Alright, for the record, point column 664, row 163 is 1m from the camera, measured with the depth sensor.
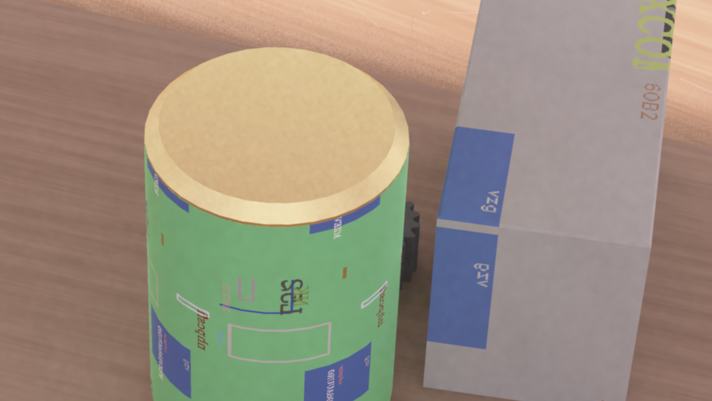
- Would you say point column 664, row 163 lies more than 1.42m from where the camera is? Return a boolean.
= false
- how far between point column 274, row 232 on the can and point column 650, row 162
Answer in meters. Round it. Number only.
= 0.16
